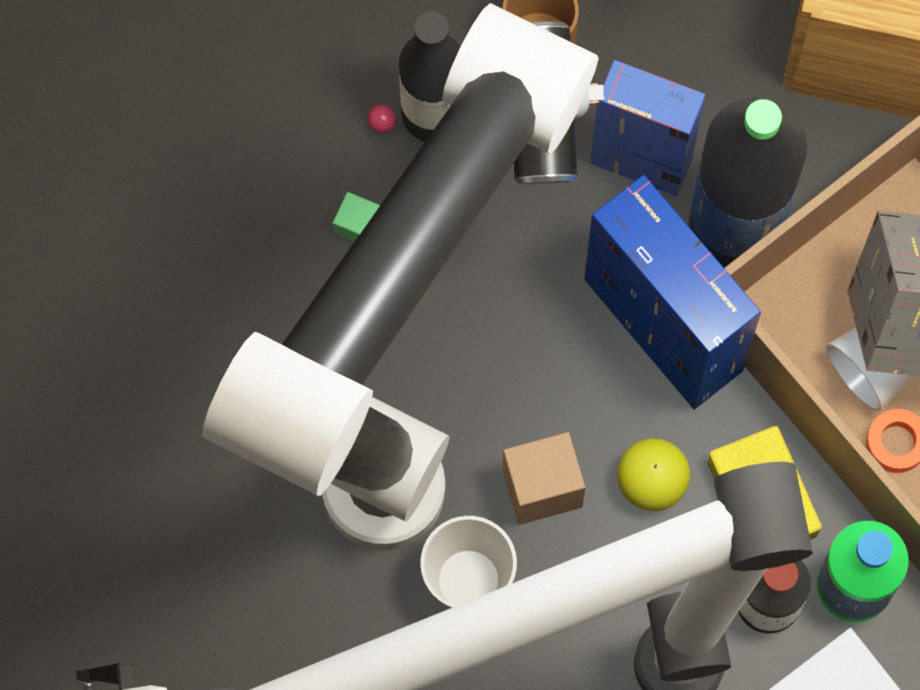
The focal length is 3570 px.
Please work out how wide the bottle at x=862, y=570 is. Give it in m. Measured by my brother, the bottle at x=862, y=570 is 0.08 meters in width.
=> 0.08 m.
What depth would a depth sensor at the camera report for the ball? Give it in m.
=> 3.97 m.
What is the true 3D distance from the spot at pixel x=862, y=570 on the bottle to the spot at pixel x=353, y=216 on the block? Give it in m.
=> 0.69 m.
